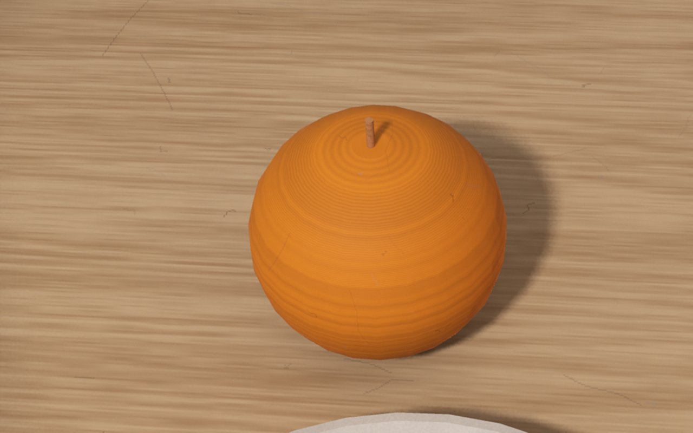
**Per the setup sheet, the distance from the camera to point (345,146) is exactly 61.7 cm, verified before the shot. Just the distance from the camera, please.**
61.7 cm

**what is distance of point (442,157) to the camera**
61.7 cm

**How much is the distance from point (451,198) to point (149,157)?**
18.7 cm

